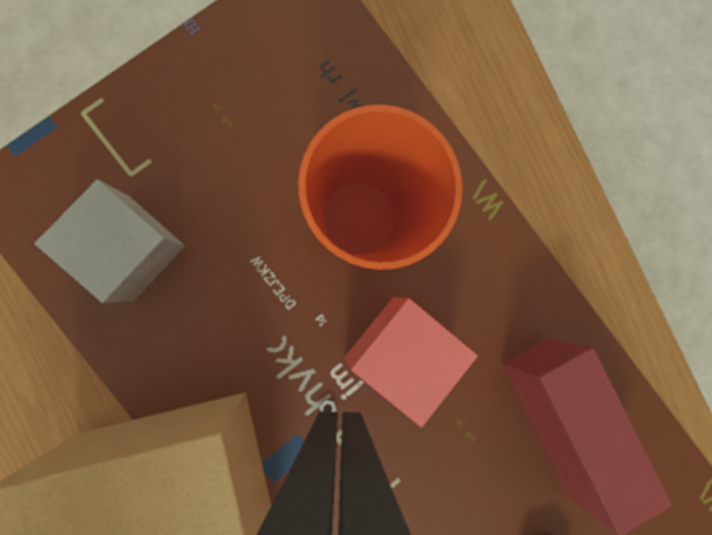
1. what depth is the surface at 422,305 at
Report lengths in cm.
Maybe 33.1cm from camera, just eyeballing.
32.8
